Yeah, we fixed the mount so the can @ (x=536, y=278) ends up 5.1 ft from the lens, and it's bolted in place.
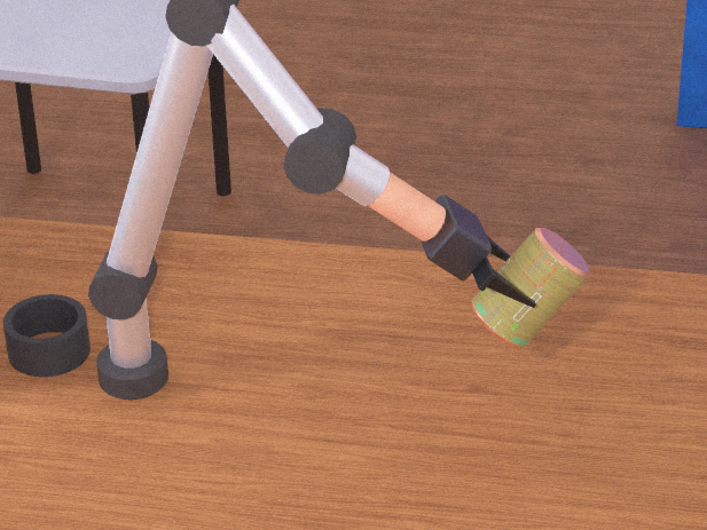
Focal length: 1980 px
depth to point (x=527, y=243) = 5.1 ft
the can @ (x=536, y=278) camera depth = 5.1 ft
